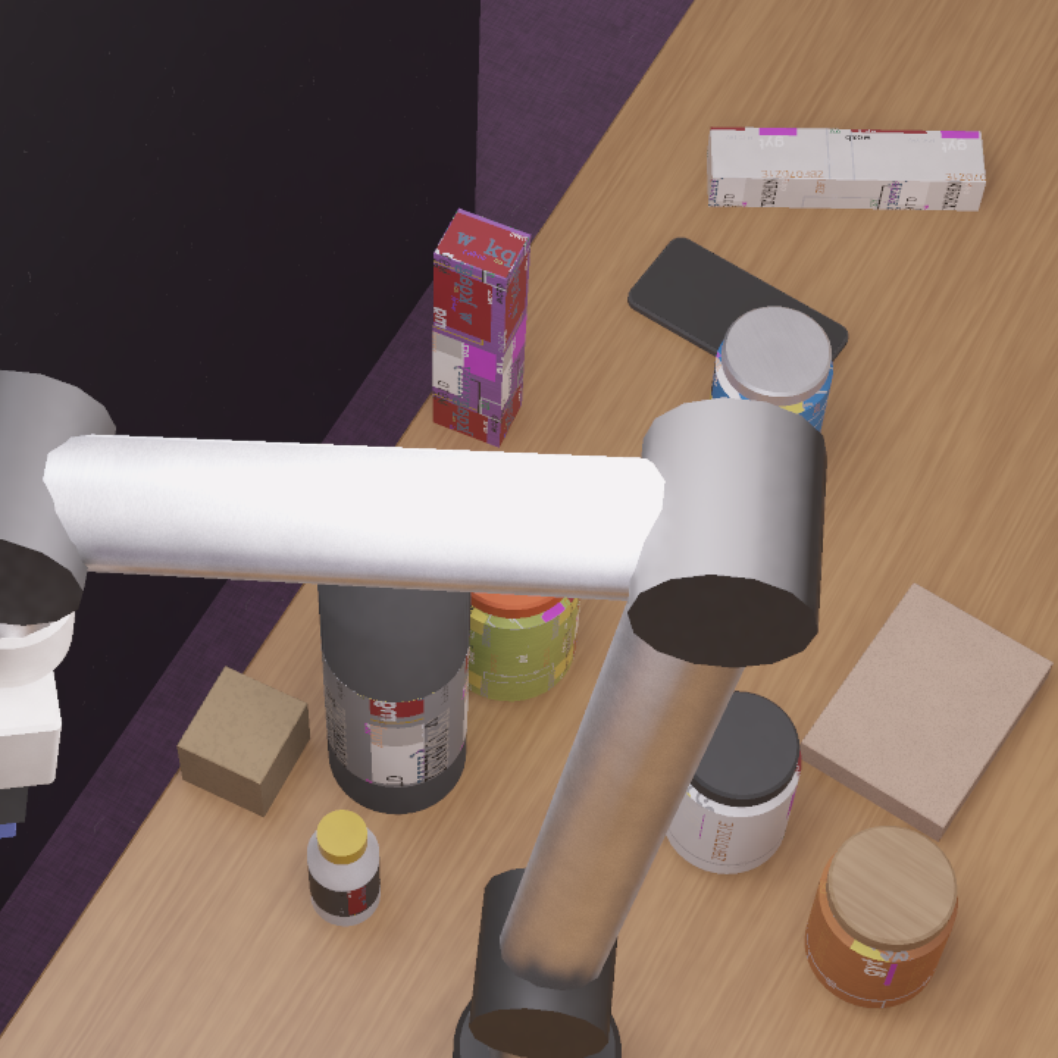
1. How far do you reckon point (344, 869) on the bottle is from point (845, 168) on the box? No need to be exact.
~0.7 m
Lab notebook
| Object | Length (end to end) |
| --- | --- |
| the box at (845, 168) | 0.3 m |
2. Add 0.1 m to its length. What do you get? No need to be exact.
0.4 m
